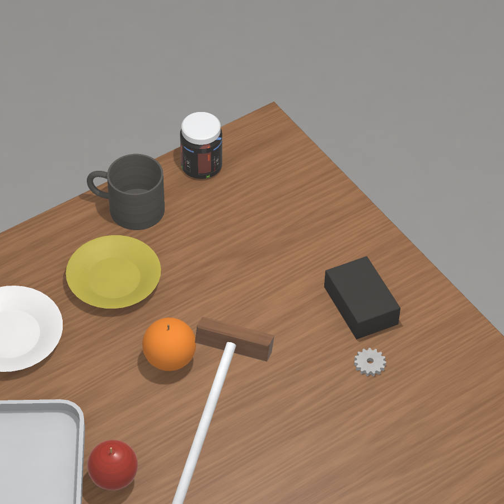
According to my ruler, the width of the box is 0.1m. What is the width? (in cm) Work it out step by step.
Real size = 10.0 cm, as given
So the width is 10.0 cm.
